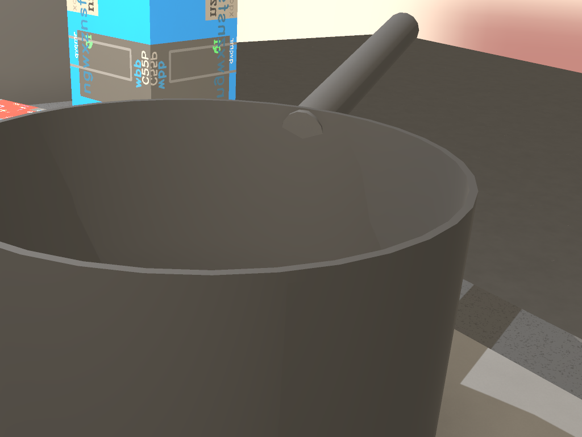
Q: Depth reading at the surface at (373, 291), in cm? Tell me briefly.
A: Roughly 21.8cm.
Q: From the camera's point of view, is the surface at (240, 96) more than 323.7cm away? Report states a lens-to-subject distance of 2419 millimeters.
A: Nope.
